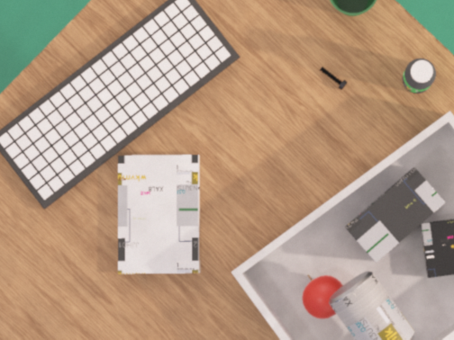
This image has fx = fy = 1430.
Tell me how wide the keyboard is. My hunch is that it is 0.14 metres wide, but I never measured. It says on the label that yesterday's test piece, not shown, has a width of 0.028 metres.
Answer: About 0.13 metres.
